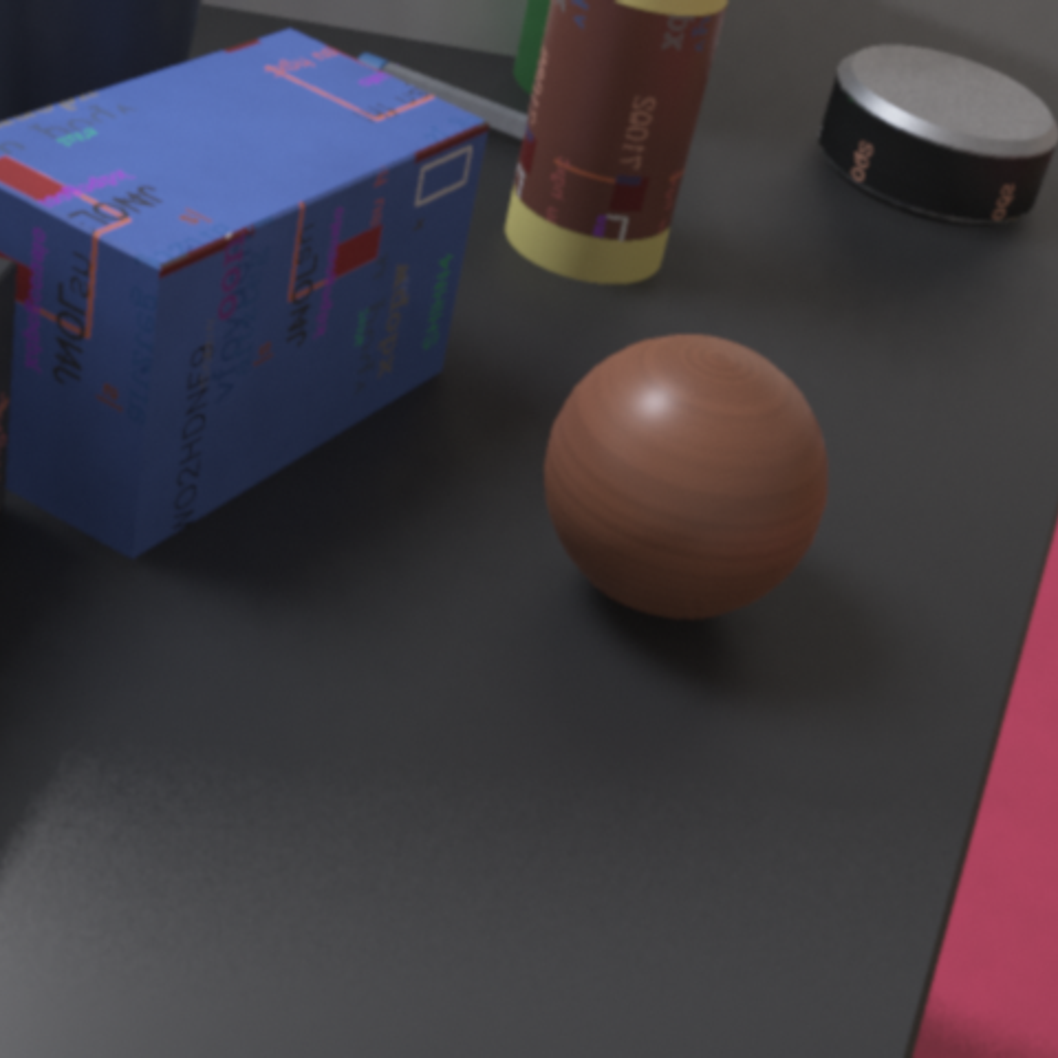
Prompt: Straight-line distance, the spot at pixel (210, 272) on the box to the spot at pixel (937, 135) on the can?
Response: about 33.2 cm

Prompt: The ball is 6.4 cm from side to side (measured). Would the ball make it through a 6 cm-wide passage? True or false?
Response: false

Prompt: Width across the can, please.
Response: about 8.1 cm

